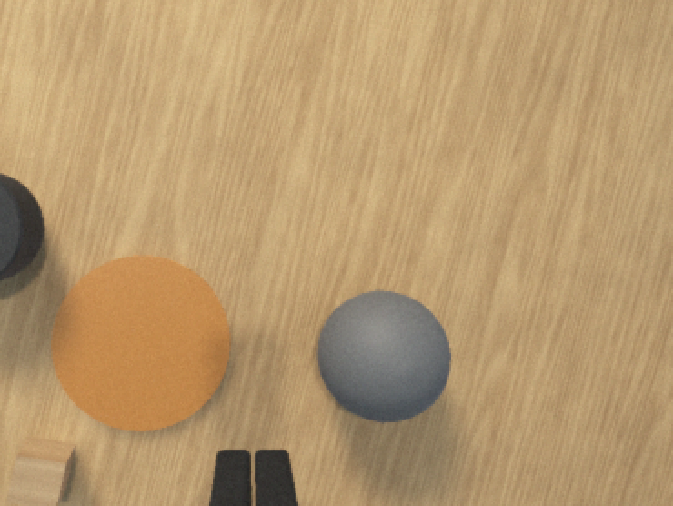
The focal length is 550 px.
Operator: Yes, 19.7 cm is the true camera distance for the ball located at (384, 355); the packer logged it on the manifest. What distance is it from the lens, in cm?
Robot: 19.7 cm
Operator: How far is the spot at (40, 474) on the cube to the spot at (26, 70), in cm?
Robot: 15.8 cm
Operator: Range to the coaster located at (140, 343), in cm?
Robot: 21.7 cm
